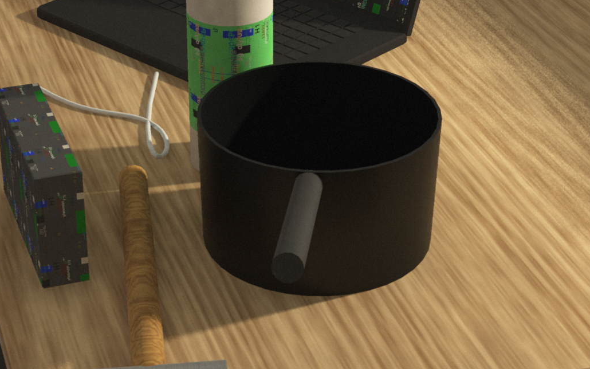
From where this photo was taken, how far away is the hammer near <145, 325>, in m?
roughly 1.128 m
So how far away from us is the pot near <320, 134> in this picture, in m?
roughly 1.353 m
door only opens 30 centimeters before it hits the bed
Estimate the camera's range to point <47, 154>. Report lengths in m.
roughly 1.197 m
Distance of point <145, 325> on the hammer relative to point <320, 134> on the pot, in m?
roughly 0.301 m
